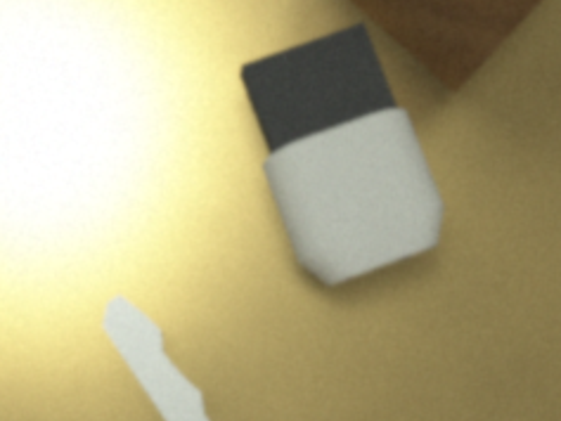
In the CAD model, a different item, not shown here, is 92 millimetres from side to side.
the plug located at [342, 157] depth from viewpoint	159 millimetres
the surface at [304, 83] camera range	163 millimetres
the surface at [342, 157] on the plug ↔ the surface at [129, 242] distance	42 millimetres
